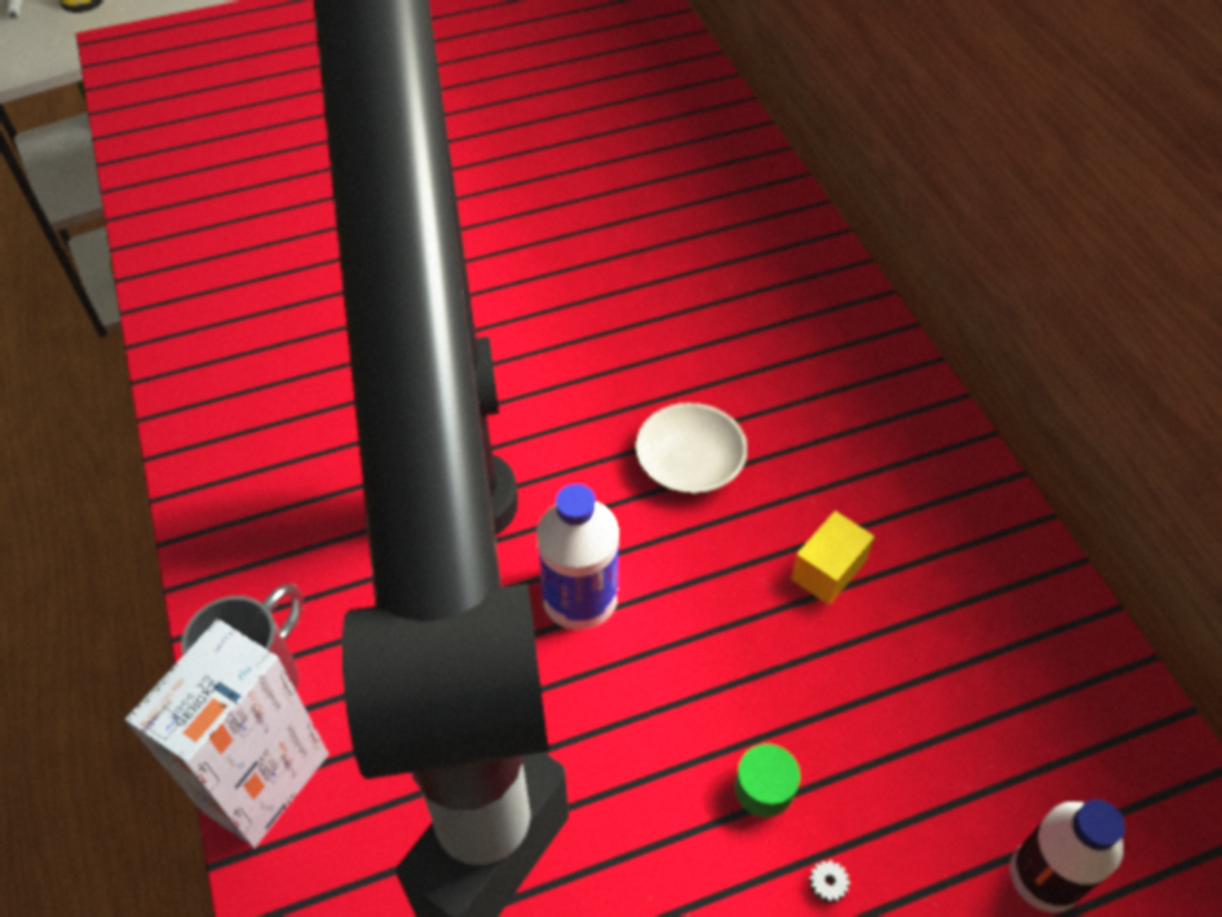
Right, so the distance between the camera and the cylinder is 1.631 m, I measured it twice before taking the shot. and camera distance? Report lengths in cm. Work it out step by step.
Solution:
Distance from the camera = 163.1 cm (given)
Answer: 163.1 cm
